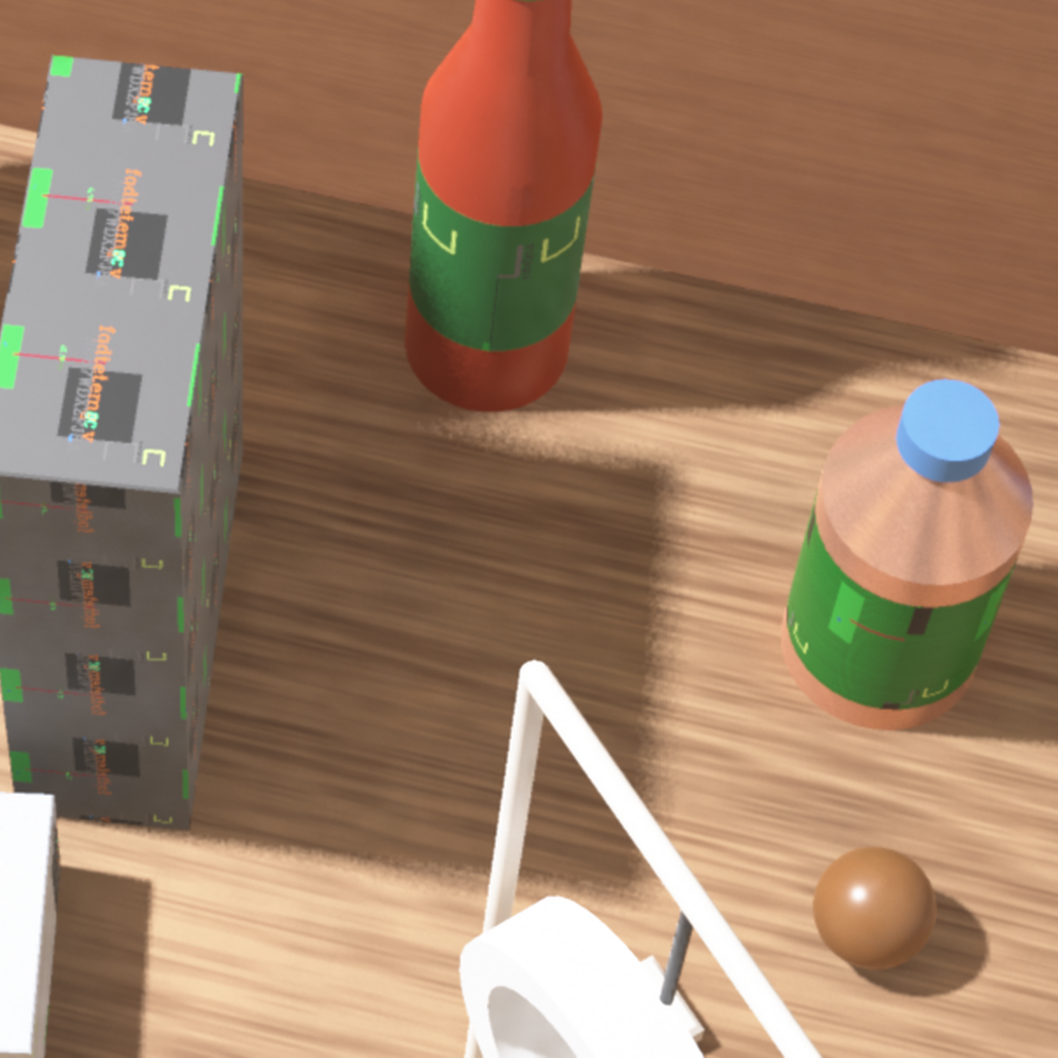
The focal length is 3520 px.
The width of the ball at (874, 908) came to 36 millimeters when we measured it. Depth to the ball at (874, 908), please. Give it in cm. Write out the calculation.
True size ≈ 3.6 cm (given)
Edges: (813, 907), (936, 907)
Apparent size = 936 − 813 = 123 px
Distance from the camera = focal length × true size ÷ apparent size = 3520 × 3.6 ÷ 123 = 103.0 cm
